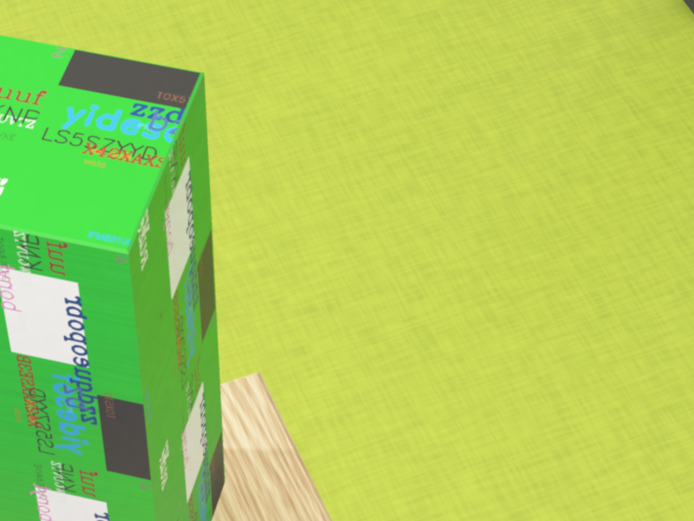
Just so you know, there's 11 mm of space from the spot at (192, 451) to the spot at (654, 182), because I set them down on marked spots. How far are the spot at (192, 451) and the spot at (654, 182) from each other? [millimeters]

About 1380 mm, going by the photo. Is 11 mm a typo?

